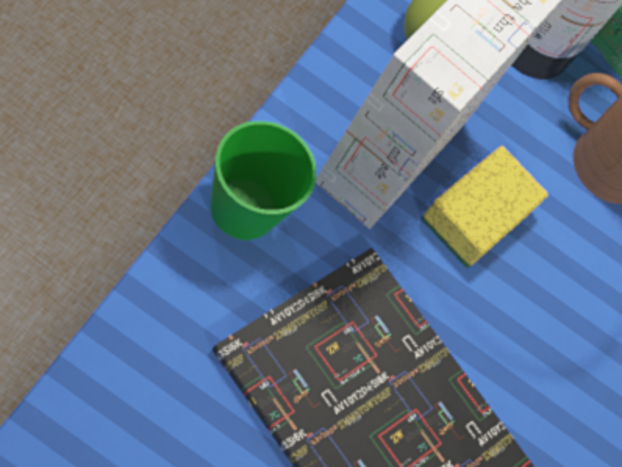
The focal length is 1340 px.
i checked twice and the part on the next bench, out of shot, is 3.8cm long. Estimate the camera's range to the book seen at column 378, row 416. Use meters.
1.056 metres.
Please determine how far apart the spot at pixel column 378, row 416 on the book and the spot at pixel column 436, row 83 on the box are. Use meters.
0.273 metres.
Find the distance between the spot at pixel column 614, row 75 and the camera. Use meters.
1.278 metres.
